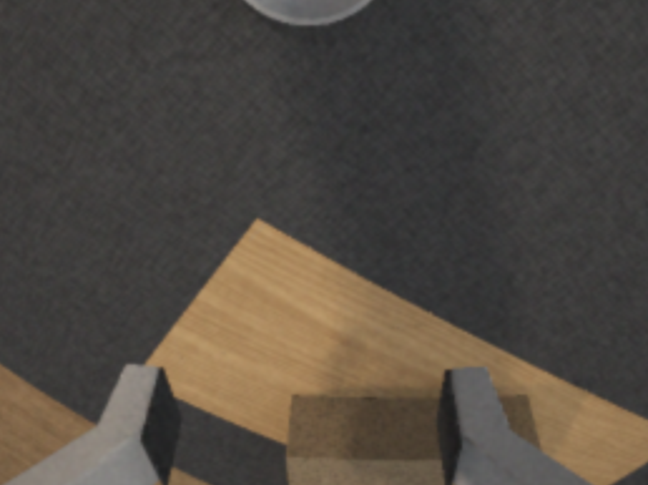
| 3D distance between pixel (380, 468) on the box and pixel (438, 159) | 24 cm. |
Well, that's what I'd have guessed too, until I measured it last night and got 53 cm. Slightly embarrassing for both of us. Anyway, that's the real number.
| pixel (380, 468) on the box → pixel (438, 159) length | 53 cm. |
